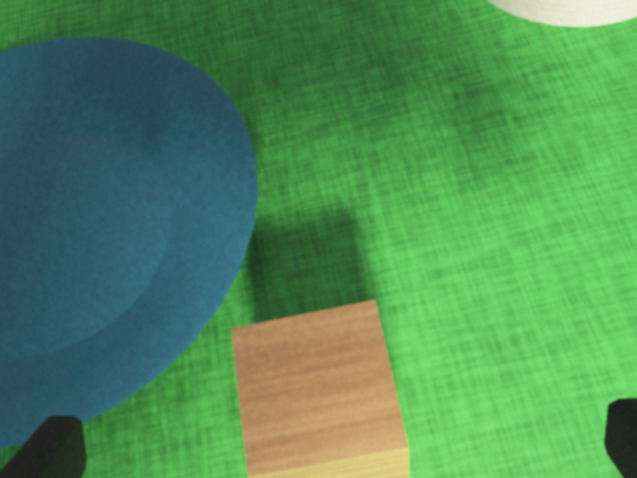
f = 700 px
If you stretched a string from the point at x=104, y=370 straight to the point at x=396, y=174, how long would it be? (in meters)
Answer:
Estimated: 0.139 meters.
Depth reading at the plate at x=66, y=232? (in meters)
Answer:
Estimated at 0.293 meters.
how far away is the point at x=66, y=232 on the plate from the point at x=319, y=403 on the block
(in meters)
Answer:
I get 0.15 meters.
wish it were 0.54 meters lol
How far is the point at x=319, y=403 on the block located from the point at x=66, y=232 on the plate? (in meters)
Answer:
Around 0.15 meters, point to point.
